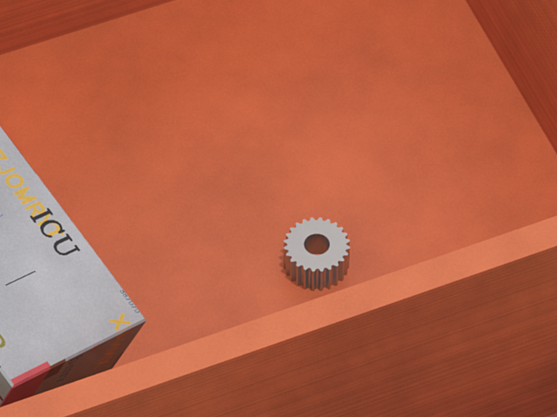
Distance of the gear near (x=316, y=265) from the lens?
1.065 m or so.

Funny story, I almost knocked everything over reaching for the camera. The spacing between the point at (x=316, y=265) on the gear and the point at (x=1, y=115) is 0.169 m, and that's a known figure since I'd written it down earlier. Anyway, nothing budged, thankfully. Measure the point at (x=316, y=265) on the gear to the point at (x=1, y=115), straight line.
0.169 m, going by the figure you gave.

